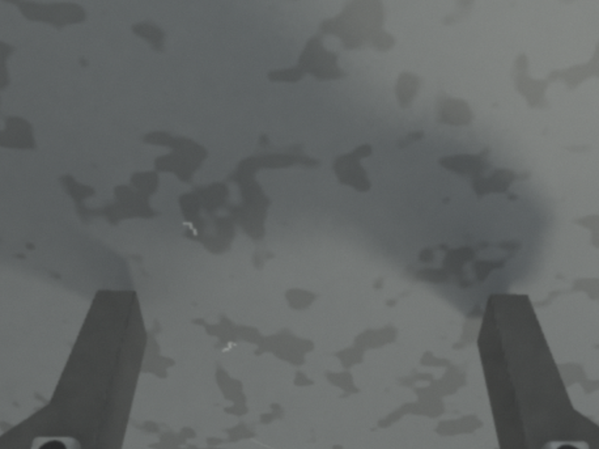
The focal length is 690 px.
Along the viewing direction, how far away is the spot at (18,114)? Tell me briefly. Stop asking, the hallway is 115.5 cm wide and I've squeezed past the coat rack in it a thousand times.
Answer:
Somewhere near 11.5 cm.
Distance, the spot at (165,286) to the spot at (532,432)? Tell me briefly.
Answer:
The distance is about 7.5 cm.
